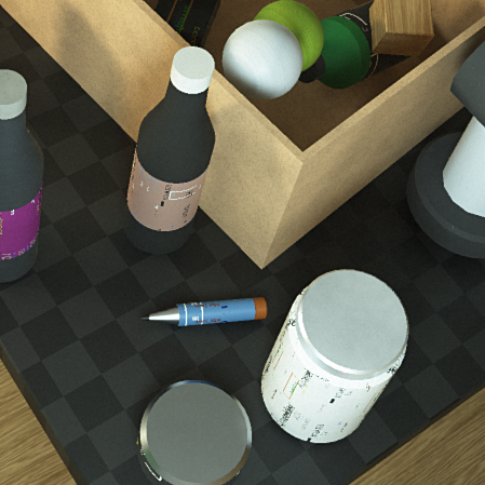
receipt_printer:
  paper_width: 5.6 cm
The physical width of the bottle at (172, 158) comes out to 5.7 cm.
